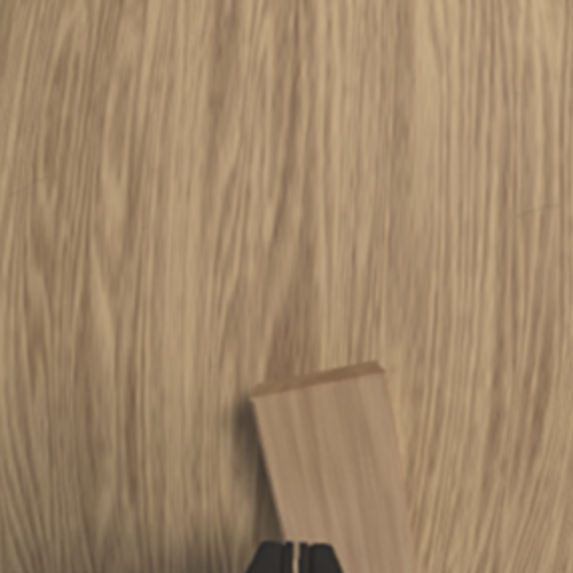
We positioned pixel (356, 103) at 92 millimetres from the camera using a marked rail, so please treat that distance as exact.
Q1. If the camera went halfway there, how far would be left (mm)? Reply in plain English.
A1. Going by the figure you gave, it's 46 millimetres.

